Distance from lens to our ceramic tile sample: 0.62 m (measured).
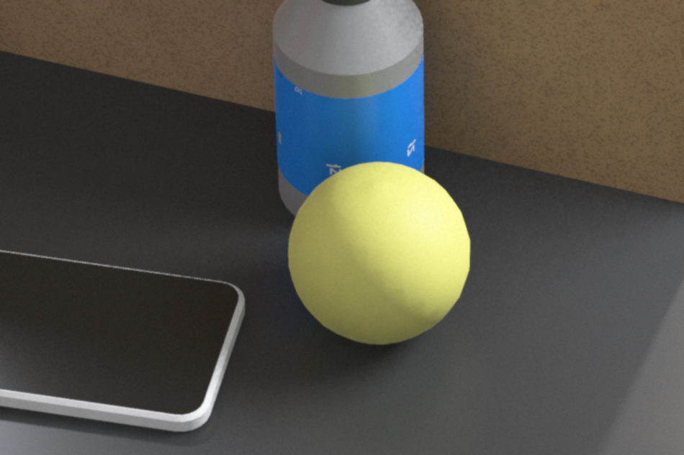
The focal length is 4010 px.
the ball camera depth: 1.44 m
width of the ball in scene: 0.07 m
